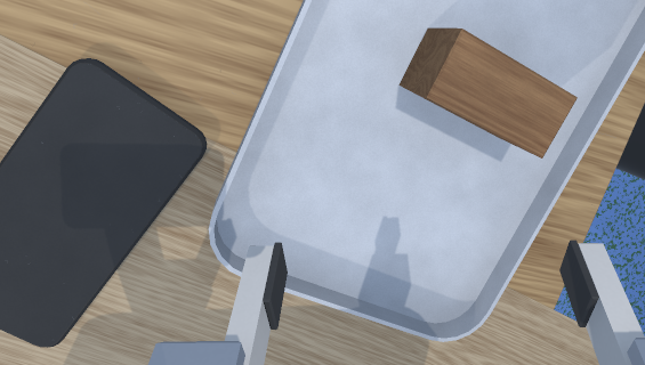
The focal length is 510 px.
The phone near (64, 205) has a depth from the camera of 267 millimeters.
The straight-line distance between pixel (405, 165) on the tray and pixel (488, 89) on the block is 75 millimeters.
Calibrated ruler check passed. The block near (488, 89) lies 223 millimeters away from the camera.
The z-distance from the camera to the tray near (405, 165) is 284 millimeters.
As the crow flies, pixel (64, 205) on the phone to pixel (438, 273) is 206 millimeters.
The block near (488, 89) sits 223 millimeters from the camera.
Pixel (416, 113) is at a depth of 276 millimeters.
